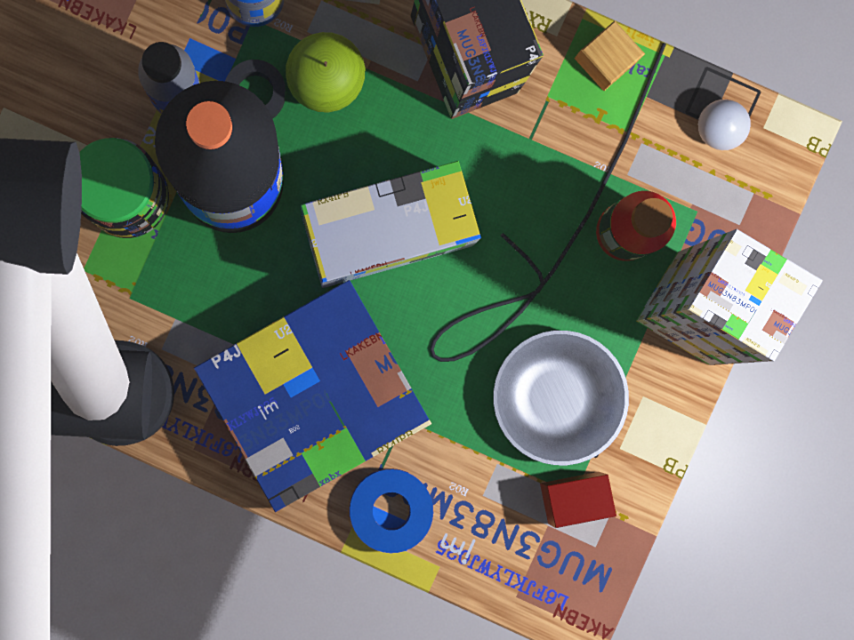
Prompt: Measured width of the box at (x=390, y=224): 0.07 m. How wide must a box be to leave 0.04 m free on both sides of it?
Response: Going by the figure you gave, it's 0.15 m.

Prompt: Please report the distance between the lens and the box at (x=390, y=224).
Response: Seen from the camera, the box at (x=390, y=224) lies at a depth of 1.37 m.

